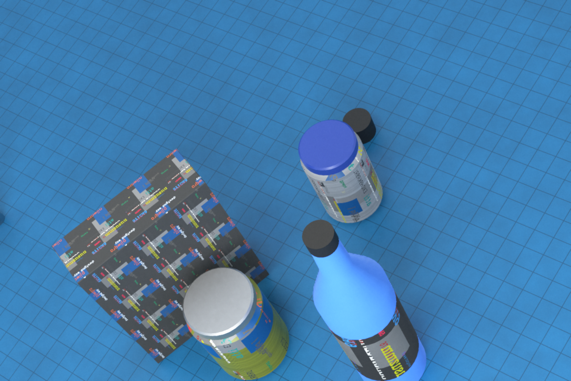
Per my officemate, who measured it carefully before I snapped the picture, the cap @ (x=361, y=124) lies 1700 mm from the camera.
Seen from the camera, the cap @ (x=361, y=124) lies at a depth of 1700 mm.
